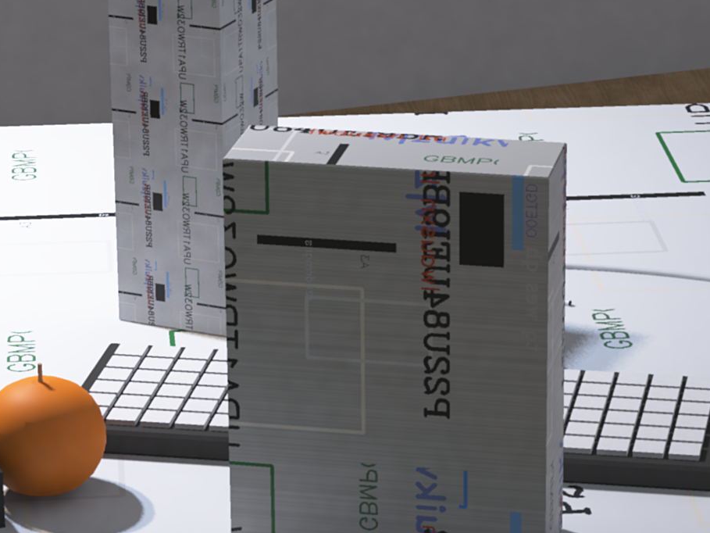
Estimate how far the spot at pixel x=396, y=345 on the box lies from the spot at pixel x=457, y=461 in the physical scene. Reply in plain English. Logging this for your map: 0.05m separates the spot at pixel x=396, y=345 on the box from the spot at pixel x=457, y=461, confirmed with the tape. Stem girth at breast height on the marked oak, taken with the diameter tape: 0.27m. You said it's 0.05m.
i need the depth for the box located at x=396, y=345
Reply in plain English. That's 1.31m.
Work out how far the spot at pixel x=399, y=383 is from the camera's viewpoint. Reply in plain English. The depth is 1.32m.
